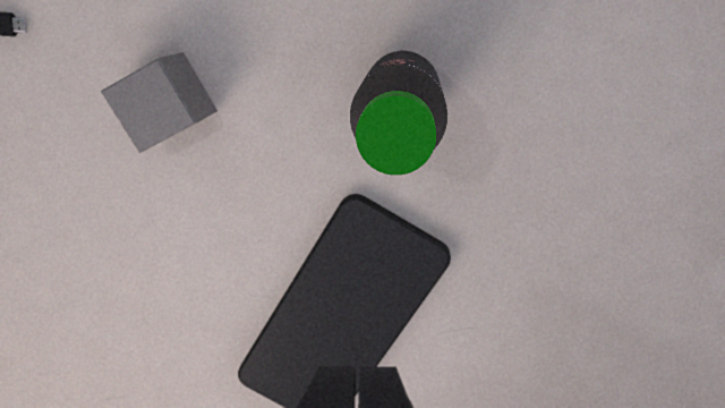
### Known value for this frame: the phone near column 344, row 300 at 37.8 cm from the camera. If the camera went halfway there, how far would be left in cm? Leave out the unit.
18.9

